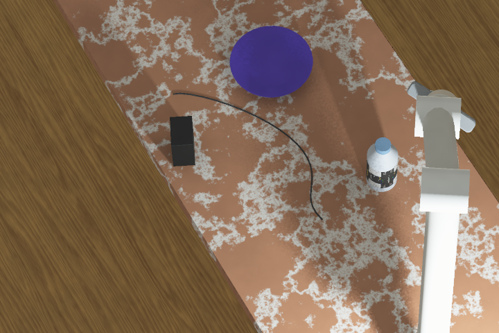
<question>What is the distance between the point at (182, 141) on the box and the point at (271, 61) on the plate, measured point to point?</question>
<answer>0.29 m.</answer>
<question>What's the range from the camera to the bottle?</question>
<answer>4.66 m.</answer>
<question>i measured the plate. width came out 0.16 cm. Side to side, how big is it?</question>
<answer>I think there's been a mix-up: it looks like 0.16 m, not 0.16 cm.</answer>
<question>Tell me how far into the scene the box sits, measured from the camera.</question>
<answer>4.71 m.</answer>
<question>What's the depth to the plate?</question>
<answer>4.89 m.</answer>
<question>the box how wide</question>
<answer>0.04 m.</answer>
